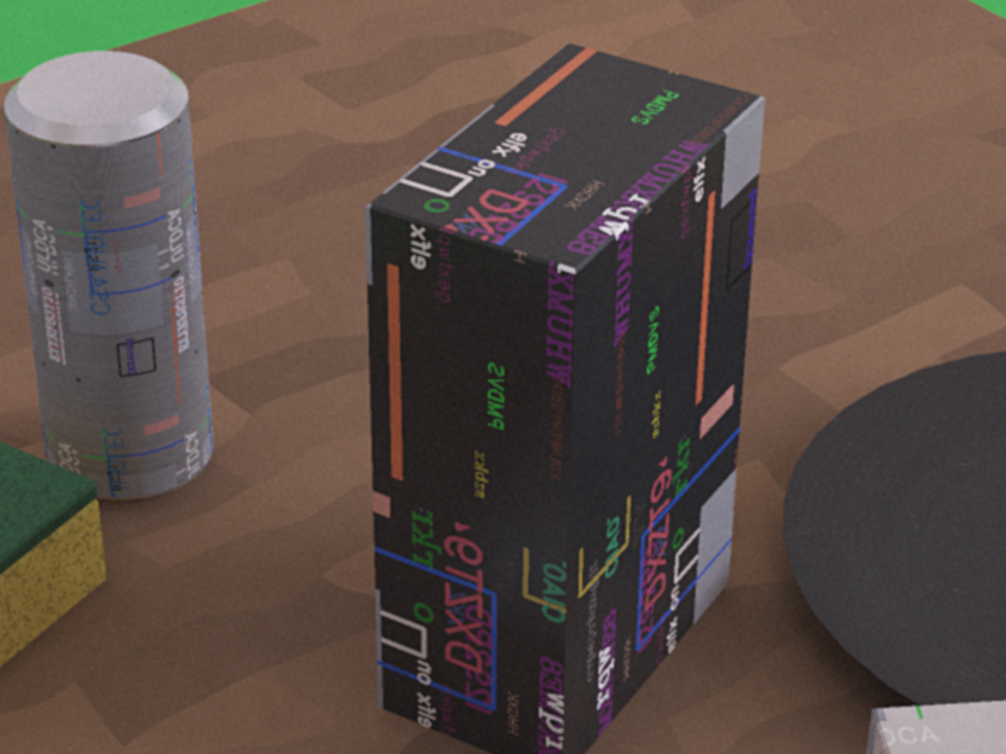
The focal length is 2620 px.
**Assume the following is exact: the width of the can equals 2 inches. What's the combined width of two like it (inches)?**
4 inches

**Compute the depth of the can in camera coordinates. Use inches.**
around 29.5 inches

